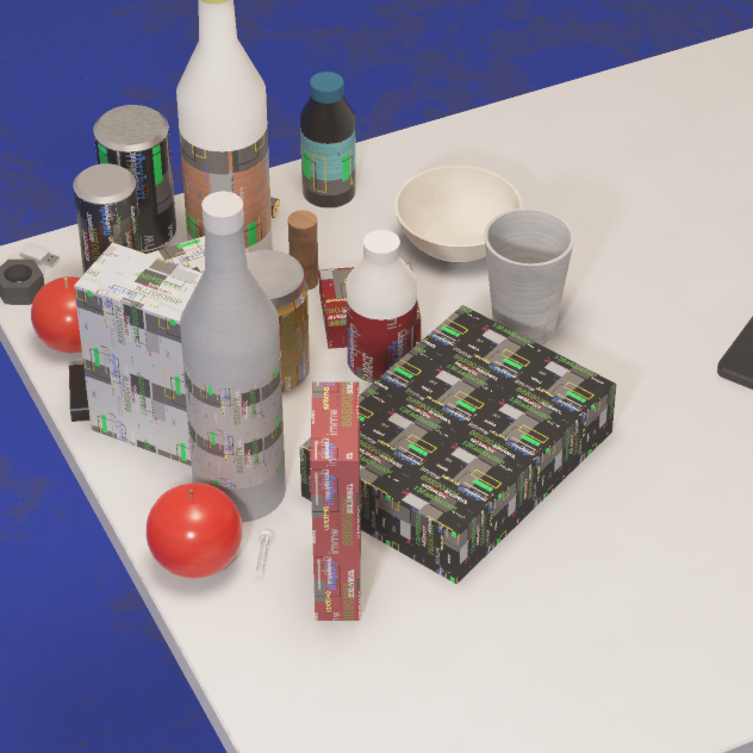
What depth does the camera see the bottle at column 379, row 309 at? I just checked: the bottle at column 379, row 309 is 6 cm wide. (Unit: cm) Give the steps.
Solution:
Real span ~ 6.0 cm (from the question)
Edges: (347, 310), (416, 310)
Apparent span = 416 - 347 = 69 px
Focal length ~ 2470 px
Distance = focal length * real span / apparent span = 2470 * 6.0 / 69 = 214.8 cm
